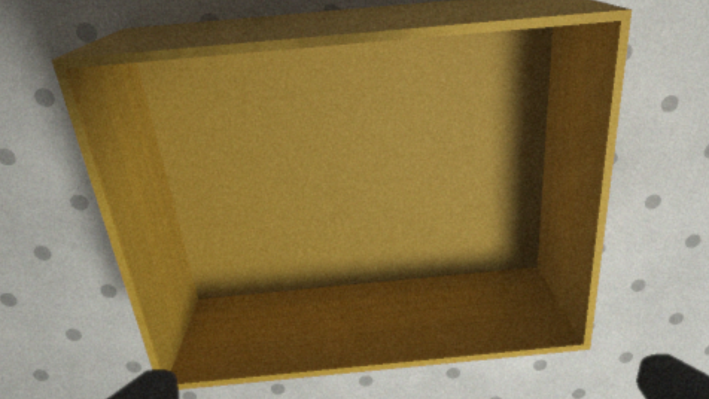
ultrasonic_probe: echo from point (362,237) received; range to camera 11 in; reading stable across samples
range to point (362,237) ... 11 in
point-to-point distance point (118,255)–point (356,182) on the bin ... 4 in
